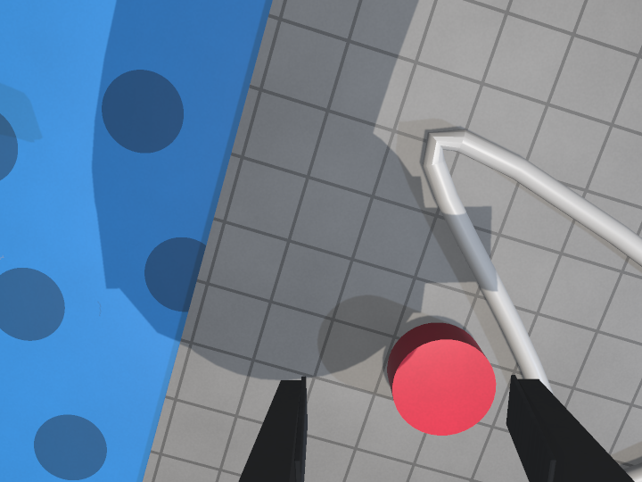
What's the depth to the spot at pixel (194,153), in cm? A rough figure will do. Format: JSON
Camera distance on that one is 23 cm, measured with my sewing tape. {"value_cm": 23}
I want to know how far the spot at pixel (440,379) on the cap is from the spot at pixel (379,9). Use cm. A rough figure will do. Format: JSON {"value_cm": 13}
